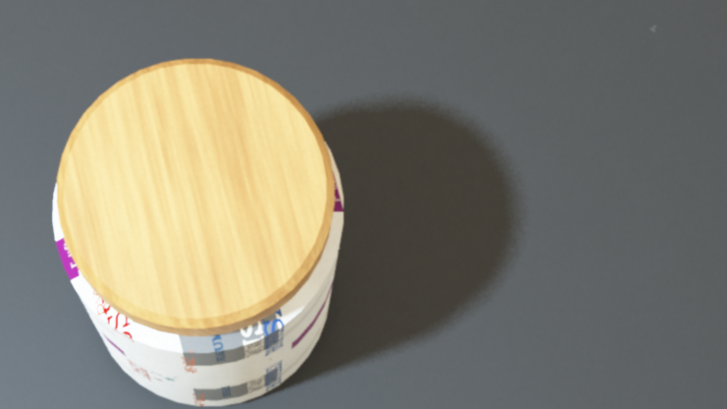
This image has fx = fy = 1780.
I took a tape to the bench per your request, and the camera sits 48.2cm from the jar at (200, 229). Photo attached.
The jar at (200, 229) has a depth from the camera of 48.2cm.
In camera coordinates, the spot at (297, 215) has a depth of 48.4cm.
